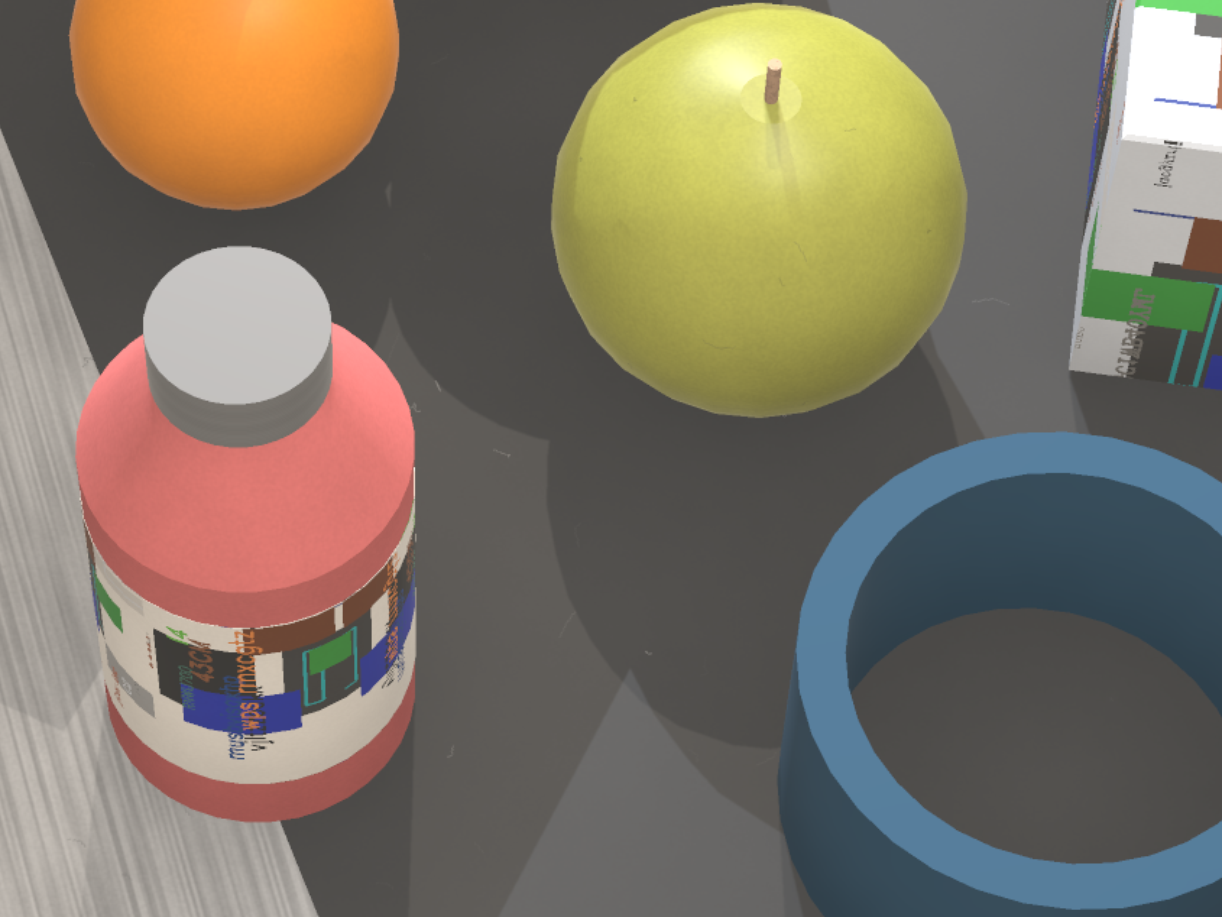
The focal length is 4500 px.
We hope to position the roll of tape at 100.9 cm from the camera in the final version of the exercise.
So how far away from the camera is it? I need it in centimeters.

80.9 cm.

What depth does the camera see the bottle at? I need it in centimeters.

72.9 cm.

